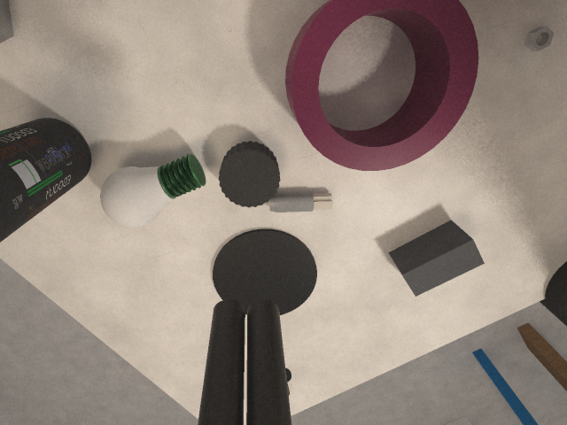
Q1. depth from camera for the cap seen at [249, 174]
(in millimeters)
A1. 251 mm.

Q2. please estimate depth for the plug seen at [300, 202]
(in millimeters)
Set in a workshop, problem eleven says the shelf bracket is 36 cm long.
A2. 277 mm.

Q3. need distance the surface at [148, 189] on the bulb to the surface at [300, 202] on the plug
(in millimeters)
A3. 115 mm.

